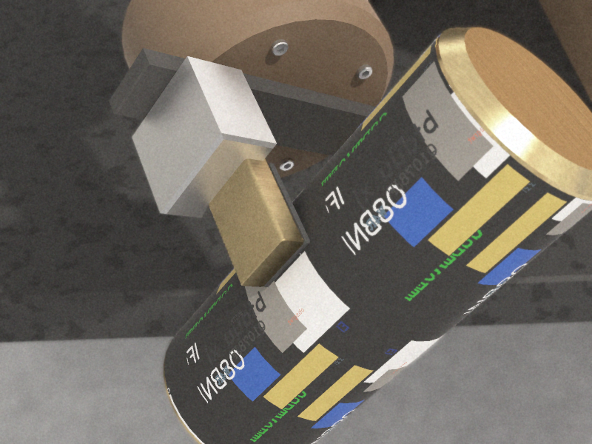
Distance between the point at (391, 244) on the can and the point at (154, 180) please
about 6.9 cm
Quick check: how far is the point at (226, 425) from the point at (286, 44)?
about 10.6 cm
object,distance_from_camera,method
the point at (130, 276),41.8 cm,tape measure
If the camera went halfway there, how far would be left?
20.9 cm
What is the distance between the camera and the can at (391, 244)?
about 20.7 cm
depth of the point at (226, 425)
about 25 cm
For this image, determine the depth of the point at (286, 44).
about 25.1 cm
